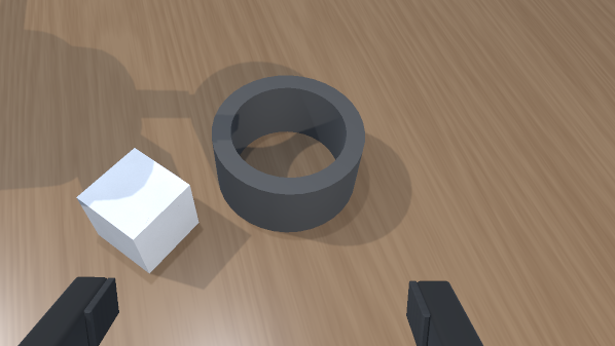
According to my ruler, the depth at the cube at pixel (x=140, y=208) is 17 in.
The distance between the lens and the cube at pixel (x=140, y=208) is 17 in.
